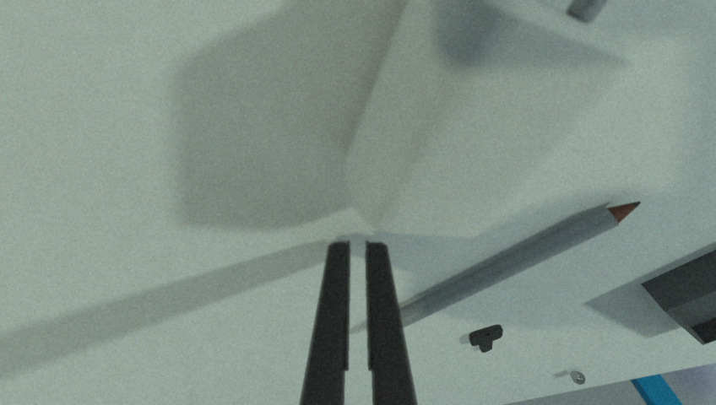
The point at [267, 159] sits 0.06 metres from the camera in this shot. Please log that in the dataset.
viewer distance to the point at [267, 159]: 0.06 metres
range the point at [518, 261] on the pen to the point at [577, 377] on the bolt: 0.24 metres
